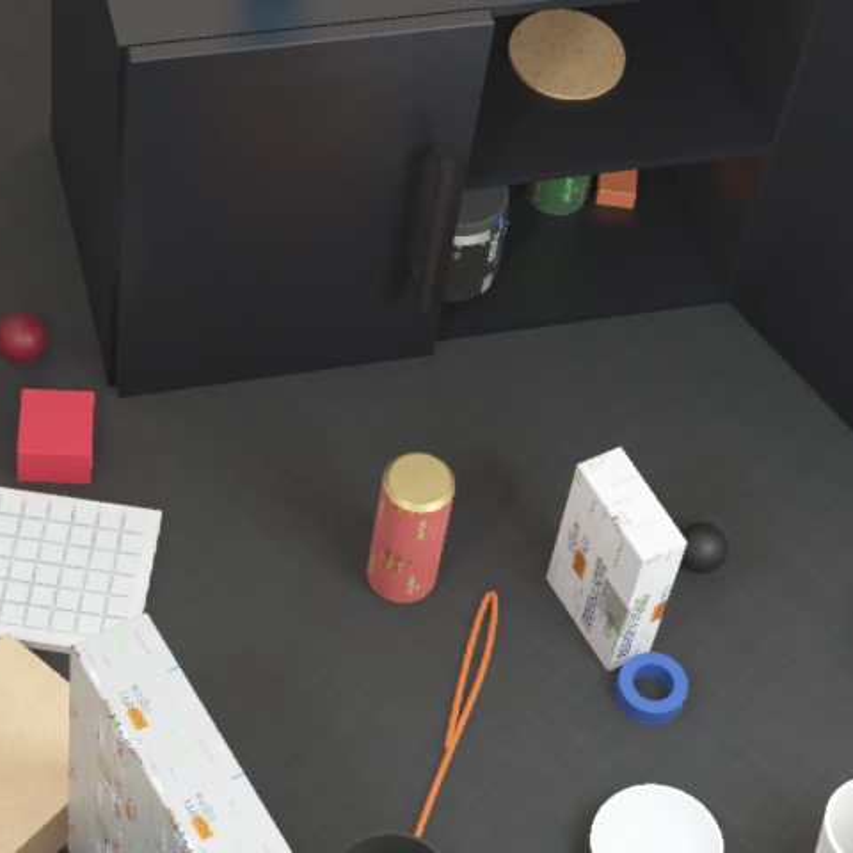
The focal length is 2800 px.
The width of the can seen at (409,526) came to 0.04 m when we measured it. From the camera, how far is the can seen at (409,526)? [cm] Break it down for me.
Physical size = 4.0 cm (from the question)
Edges: (375, 521), (445, 534)
Size in the image = √((445 − 375)² + (534 − 521)²) = 71 px
Distance = focal length × physical size ÷ size in the image = 2800 × 4.0 ÷ 71 = 157.7 cm
